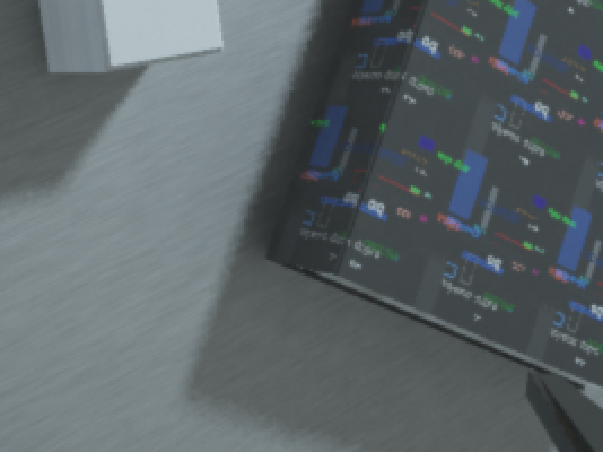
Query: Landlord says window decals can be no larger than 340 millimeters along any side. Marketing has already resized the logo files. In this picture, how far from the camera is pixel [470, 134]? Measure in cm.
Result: 37.9
